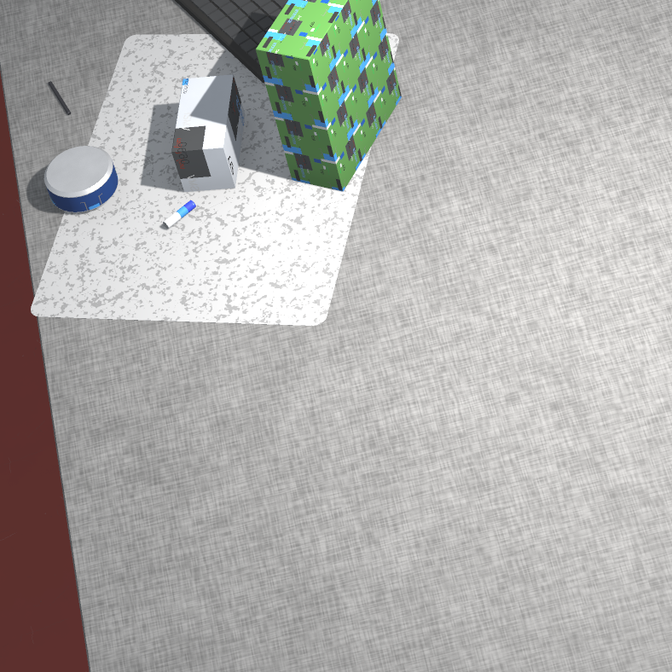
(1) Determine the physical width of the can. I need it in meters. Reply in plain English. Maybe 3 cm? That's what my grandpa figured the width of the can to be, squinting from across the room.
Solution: Around 0.08 metres, I'd say.
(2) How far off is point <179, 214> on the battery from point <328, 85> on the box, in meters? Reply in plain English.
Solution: Straight line: 0.25 metres.
